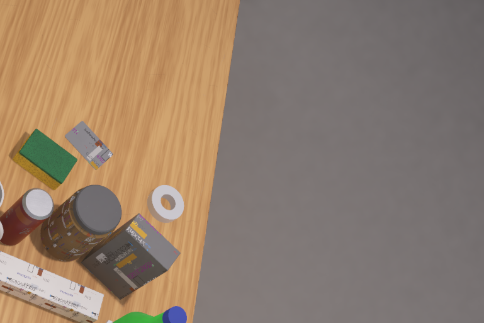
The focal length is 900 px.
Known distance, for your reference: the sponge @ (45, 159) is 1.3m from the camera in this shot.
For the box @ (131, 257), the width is 0.08m.
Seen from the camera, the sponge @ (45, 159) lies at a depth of 1.3m.
